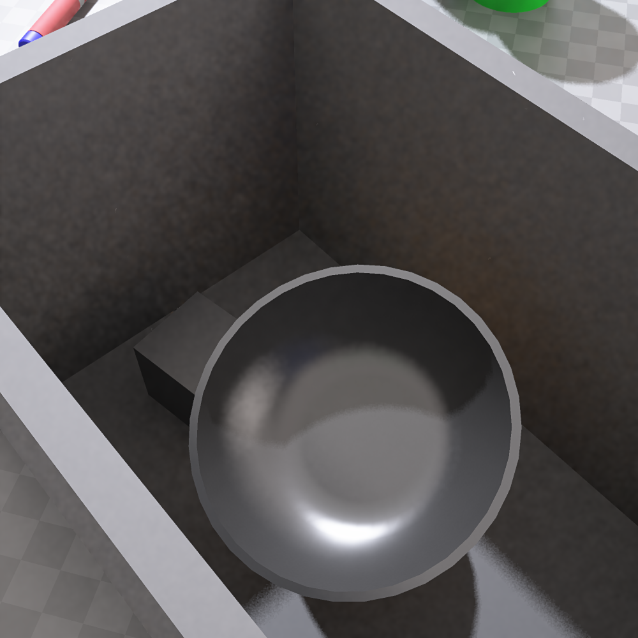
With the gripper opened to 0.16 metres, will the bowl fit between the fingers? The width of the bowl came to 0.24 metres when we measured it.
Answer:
no
